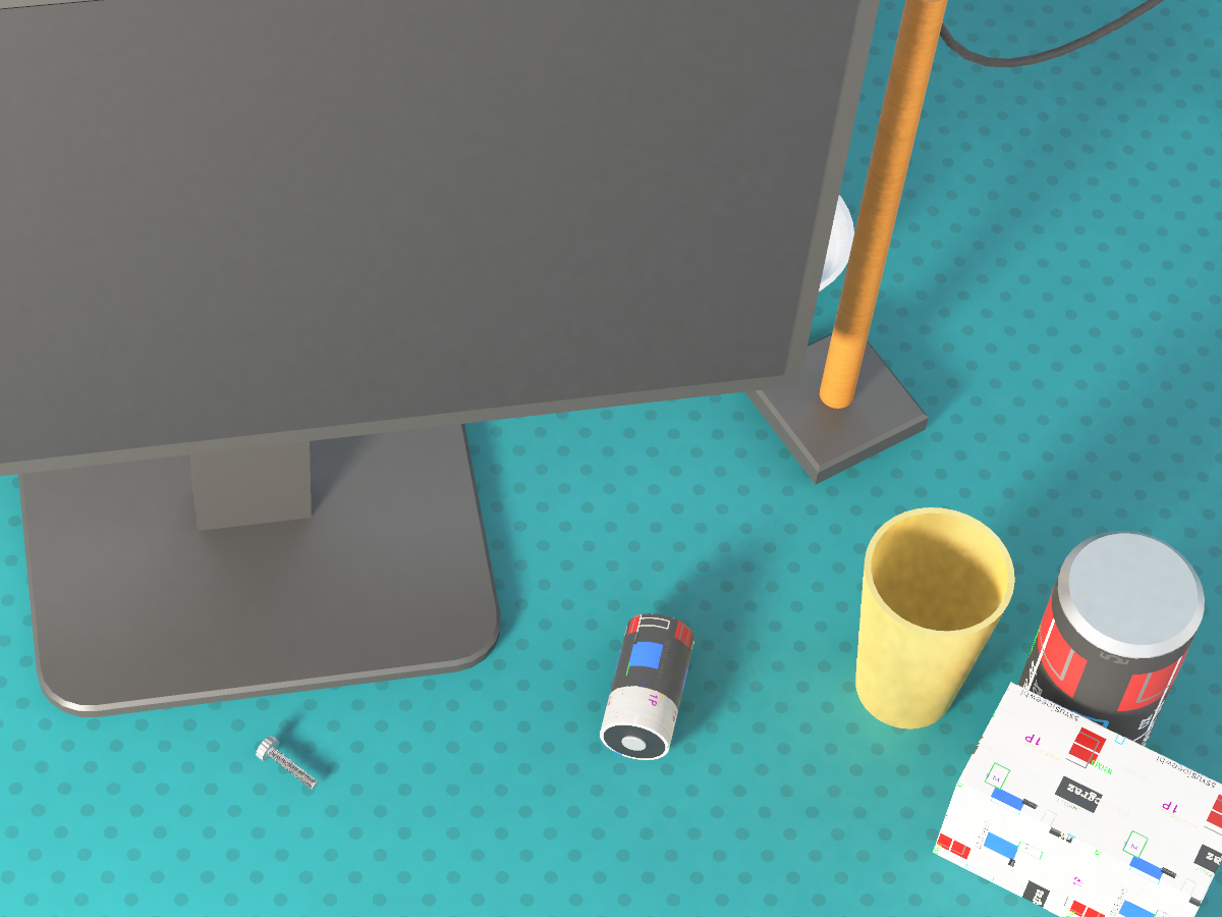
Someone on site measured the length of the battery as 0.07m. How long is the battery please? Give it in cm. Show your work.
Real size = 7.0 cm (from the question)
No estimate is needed, so the answer is 7.0 cm.
